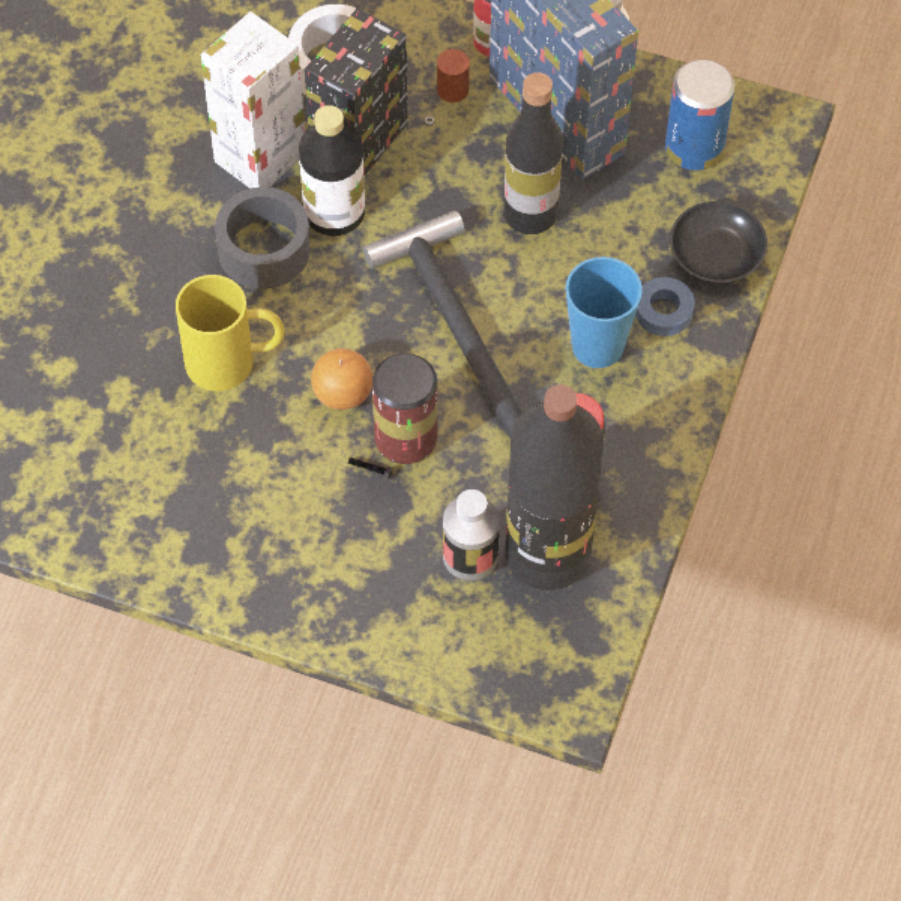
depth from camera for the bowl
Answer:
9.3 feet
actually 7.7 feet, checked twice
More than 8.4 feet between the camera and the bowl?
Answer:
no
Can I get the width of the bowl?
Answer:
0.3 feet
